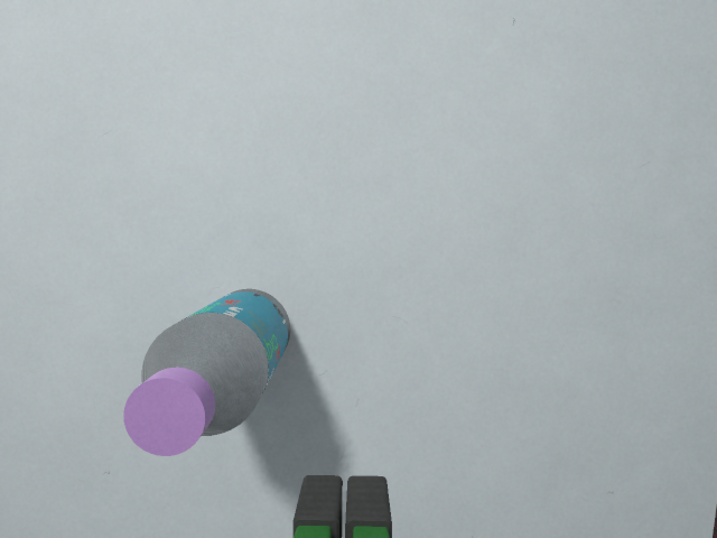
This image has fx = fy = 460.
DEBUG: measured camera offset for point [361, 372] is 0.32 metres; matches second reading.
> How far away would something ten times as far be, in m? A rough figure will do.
3.2
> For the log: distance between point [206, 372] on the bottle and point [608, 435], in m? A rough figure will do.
0.29
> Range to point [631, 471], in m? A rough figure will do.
0.33
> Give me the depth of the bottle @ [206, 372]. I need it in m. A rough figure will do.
0.19
